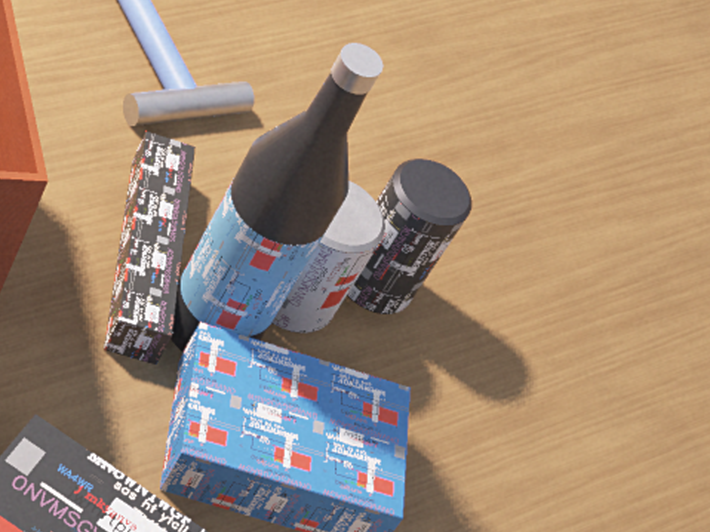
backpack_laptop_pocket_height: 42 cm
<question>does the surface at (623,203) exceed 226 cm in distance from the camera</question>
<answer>no</answer>
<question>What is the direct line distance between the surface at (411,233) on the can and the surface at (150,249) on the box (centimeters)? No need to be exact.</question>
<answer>I'd say 20 cm.</answer>
